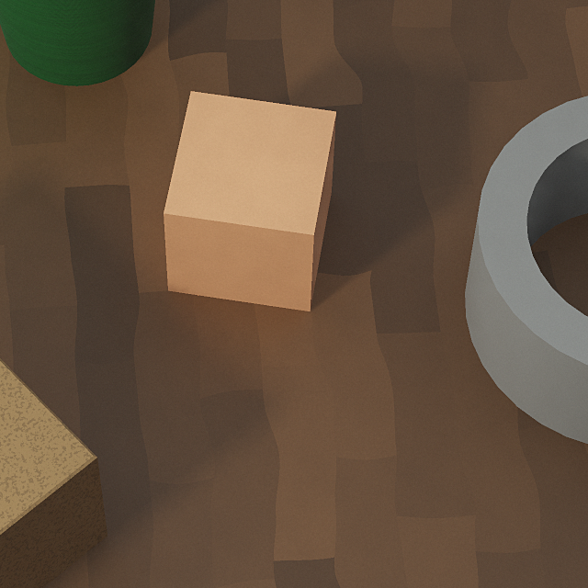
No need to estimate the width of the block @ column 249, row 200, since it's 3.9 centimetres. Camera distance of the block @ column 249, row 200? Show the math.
Physical size = 3.9 cm, as given
Opposite edges: (169, 189), (327, 212)
Size in the image = sqrt((327 - 169)^2 + (212 - 189)^2) = 160 px
Focal length: about 2230 px
Distance = focal length * physical size / size in the image = 2230 * 3.9 / 160 = 54.4 cm
